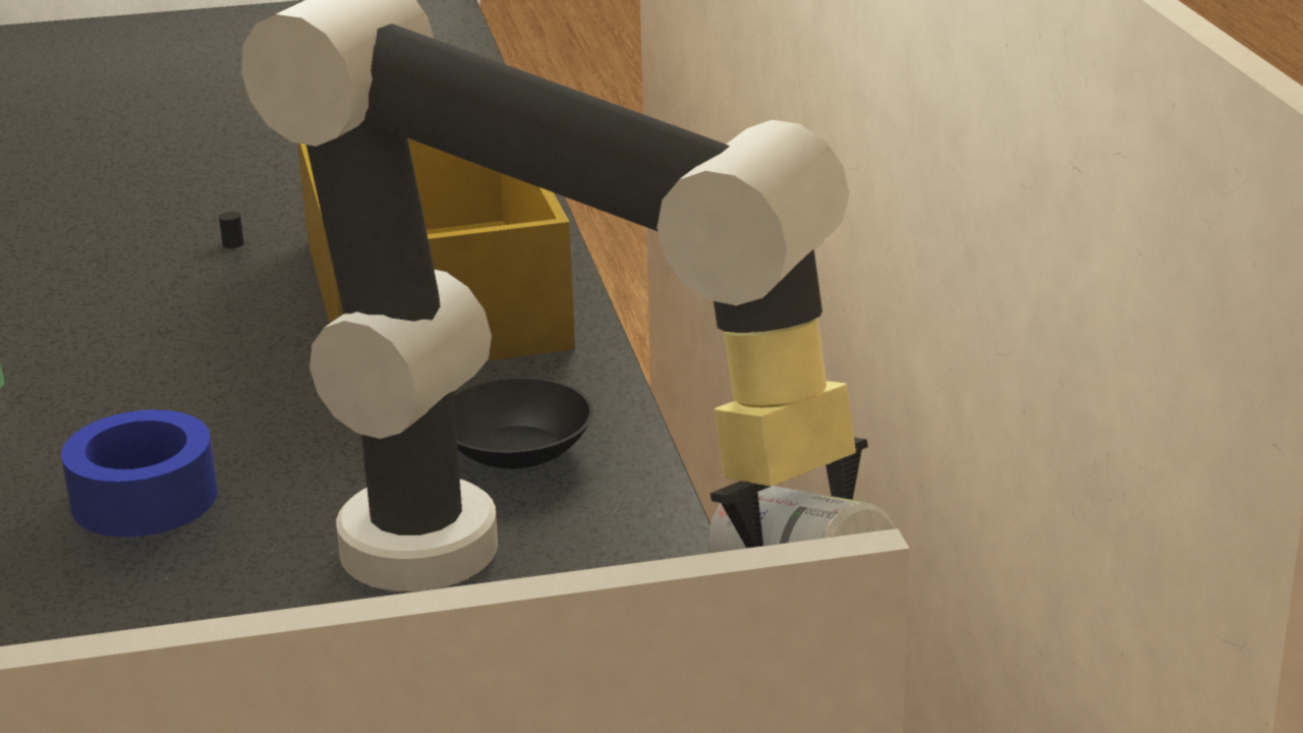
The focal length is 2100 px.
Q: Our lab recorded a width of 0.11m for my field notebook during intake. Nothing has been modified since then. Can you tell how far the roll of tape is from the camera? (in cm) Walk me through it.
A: Physical size ≈ 10.8 cm
Edge pixels: (66, 484), (213, 463)
Size in the image = √((213 − 66)² + (484 − 463)²) = 148 px
Distance from the camera = focal length × physical size ÷ size in the image = 2100 × 10.8 ÷ 148 = 153.2 cm
